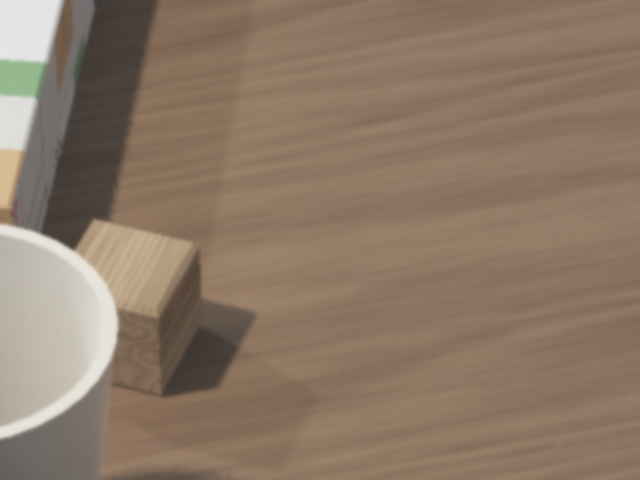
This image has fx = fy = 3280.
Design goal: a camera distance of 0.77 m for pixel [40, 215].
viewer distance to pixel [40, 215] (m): 0.86
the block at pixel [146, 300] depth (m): 0.8
